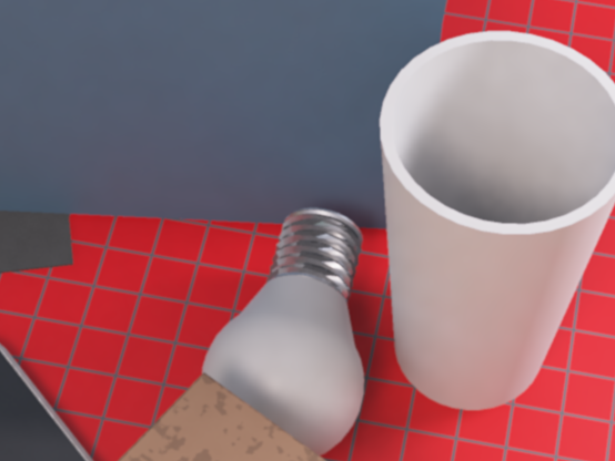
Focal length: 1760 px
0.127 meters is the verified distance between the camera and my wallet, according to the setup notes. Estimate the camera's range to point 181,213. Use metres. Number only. 0.572
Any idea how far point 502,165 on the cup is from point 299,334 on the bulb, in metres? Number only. 0.078
